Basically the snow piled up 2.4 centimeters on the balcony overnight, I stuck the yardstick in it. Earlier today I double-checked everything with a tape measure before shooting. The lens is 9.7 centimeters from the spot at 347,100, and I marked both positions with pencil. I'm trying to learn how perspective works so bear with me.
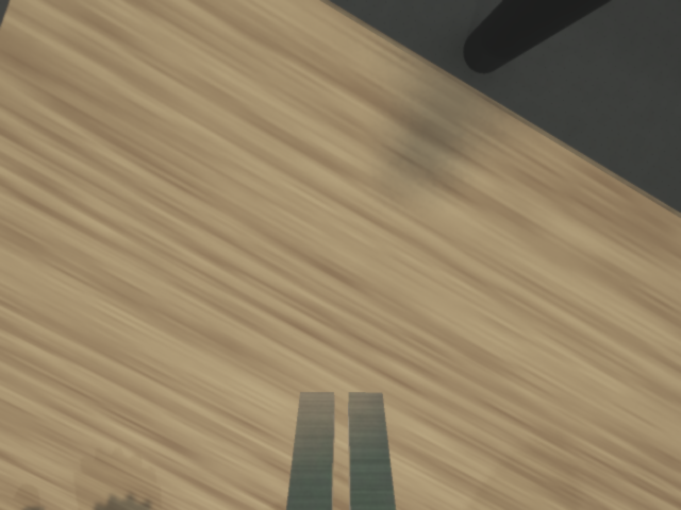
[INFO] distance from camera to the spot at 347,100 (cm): 9.7
